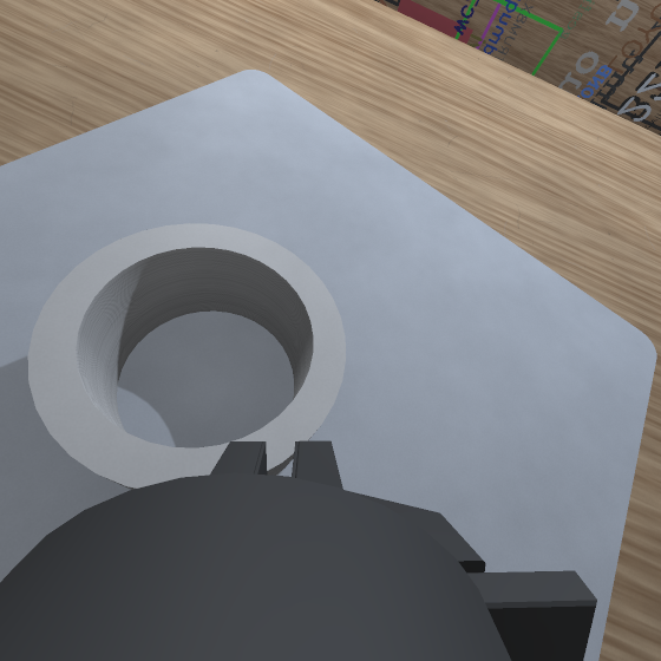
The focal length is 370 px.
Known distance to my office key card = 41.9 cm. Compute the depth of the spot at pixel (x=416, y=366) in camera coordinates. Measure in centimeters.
19.7 cm or so.
